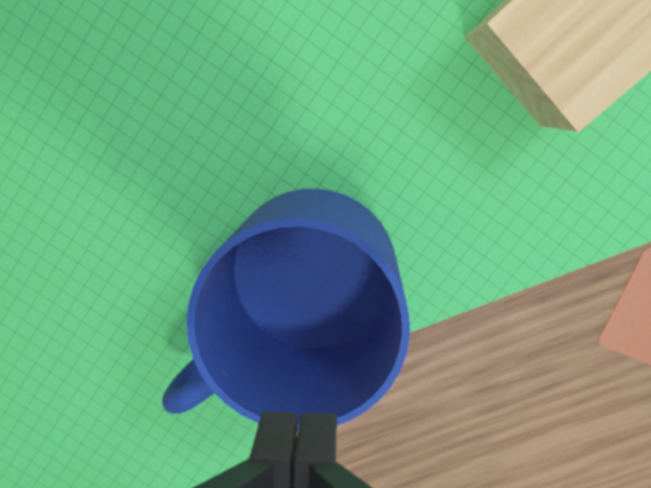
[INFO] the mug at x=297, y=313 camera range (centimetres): 33
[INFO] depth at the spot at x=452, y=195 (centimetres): 31.7
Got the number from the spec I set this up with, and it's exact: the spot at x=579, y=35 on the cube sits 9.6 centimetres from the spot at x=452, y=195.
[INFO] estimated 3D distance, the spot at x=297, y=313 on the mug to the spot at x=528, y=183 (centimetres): 13
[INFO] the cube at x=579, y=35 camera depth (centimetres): 24.7
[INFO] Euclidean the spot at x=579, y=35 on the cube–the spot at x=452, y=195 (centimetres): 9.6
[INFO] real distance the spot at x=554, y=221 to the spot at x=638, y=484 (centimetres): 15.1
